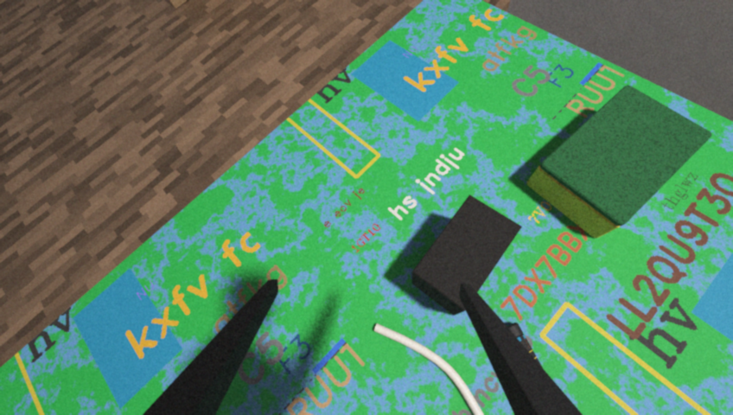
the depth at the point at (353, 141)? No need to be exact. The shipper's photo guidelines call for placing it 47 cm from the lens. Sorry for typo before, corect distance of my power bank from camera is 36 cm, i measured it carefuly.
Around 34 cm.
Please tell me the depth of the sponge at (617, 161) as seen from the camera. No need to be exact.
Around 26 cm.
